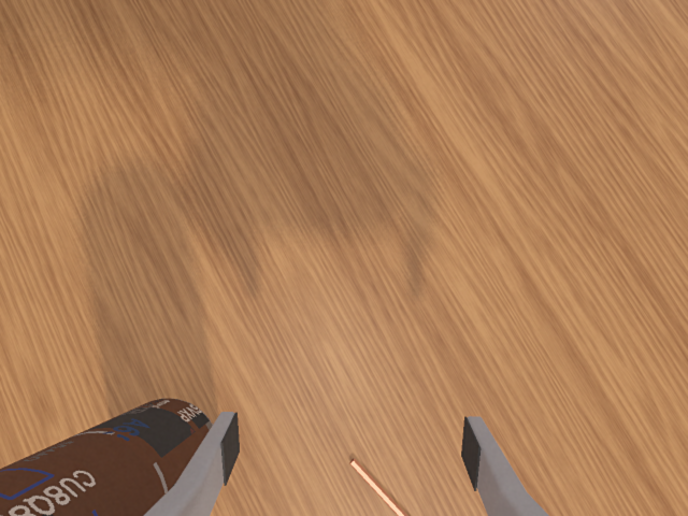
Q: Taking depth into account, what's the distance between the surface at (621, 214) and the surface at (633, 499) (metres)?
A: 0.135
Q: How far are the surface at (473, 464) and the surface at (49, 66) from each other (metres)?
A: 0.283
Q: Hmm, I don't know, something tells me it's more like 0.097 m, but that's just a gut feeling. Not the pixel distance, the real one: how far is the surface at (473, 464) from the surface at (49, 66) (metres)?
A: 0.283
